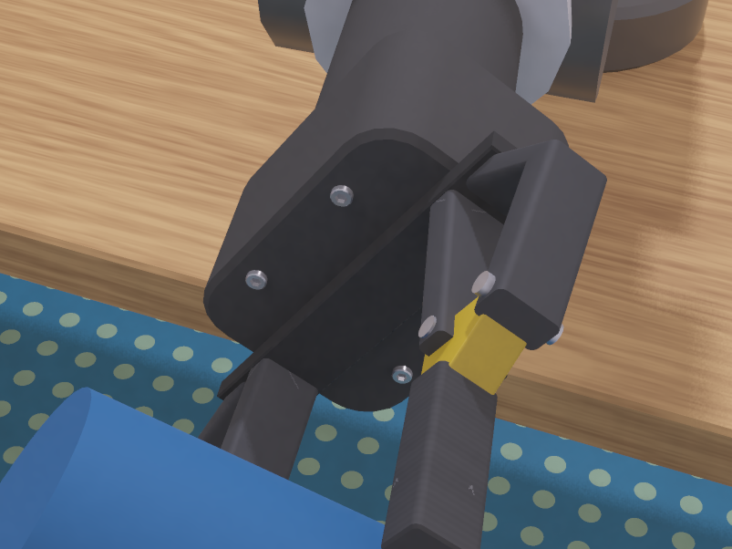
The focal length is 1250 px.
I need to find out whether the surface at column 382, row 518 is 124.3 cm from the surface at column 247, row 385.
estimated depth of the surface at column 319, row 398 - 166.3 cm
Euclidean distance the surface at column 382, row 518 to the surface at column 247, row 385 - 125.9 cm
